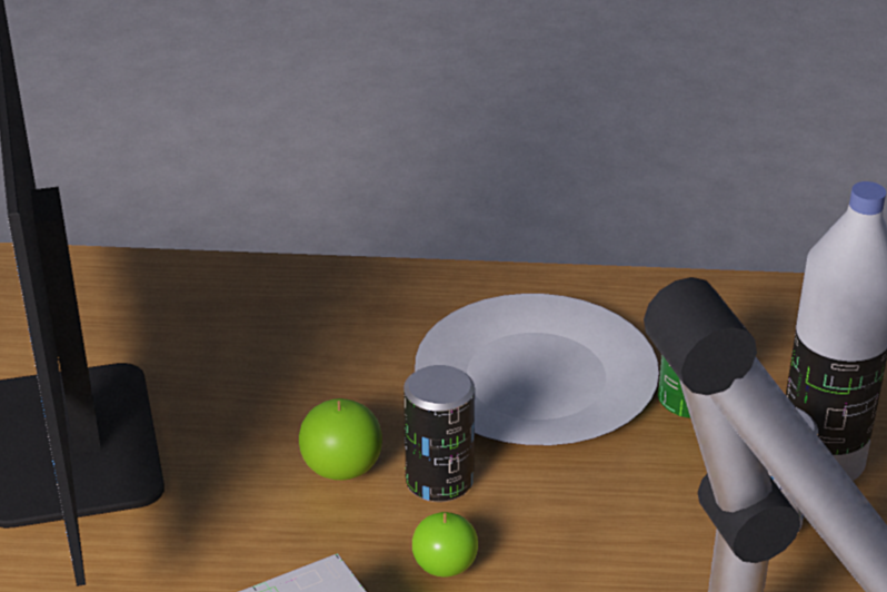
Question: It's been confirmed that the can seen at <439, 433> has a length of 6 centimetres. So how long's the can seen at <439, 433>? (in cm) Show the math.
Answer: Physical span ≈ 6.0 cm (given)
No estimate is needed, so the answer is 6.0 cm.
